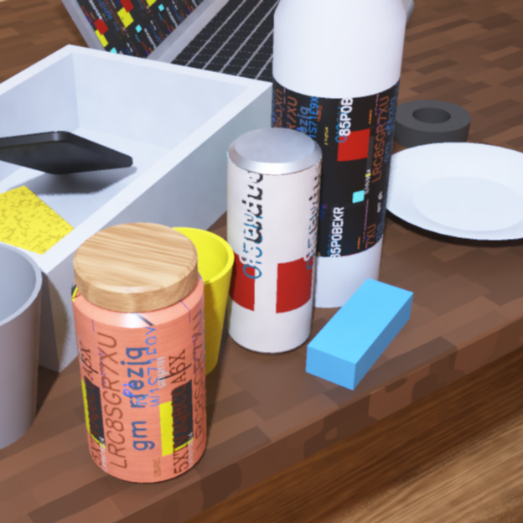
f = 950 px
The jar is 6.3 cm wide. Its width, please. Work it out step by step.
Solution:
Actual span = 6.3 cm (given)
Answer: 6.3 cm
